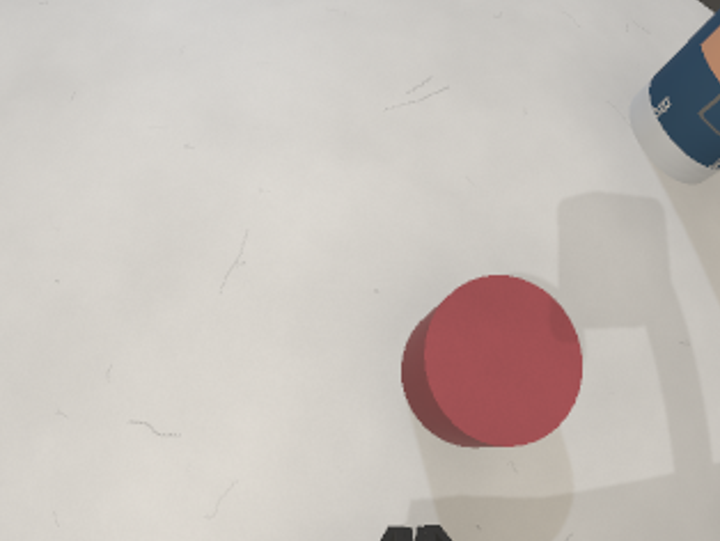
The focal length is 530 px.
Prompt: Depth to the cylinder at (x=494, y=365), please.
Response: 4.8 inches

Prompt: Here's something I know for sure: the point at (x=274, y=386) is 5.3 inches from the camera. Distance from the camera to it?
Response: 5.3 inches

